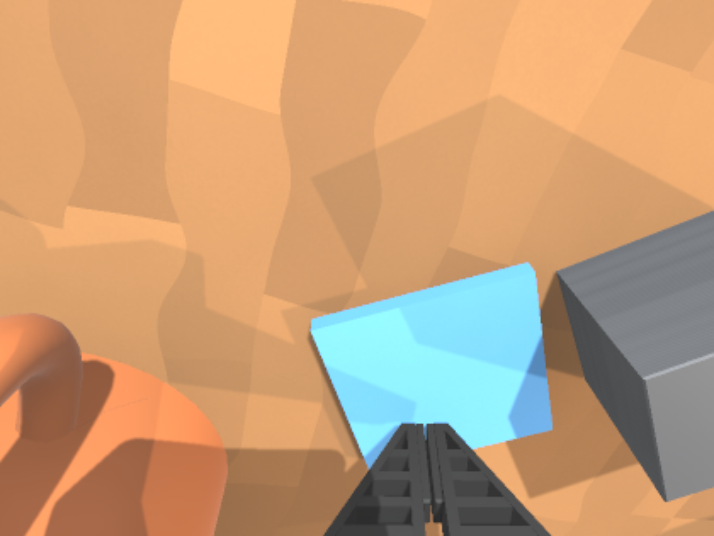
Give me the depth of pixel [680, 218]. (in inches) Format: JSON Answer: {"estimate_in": 4}
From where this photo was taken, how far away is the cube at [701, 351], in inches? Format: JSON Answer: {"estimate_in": 2.9}
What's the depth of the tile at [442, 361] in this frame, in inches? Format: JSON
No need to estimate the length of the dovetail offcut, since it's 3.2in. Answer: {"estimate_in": 4.5}
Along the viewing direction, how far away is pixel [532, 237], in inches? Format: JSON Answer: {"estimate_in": 4.1}
